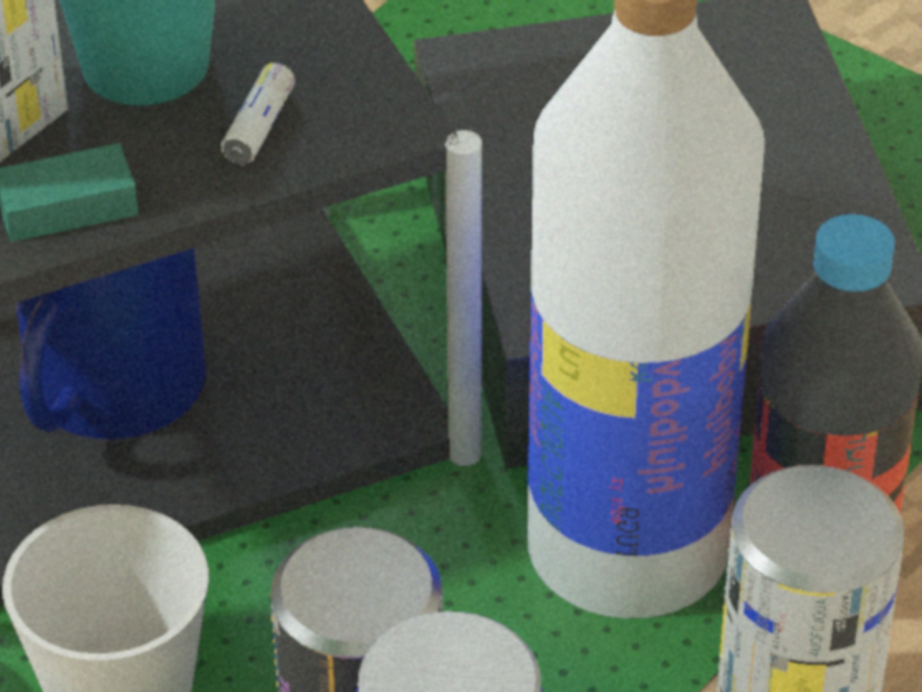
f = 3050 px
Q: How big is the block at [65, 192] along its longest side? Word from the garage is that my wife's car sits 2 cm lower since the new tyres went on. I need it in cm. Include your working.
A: Distance from the camera ≈ 122.2 cm
Edges: (0, 206), (132, 178)
Size in the image = √((132 − 0)² + (206 − 178)²) = 135 px
Real size = distance from the camera × size in the image ÷ focal length = 122.2 × 135 ÷ 3050 = 5.4 cm
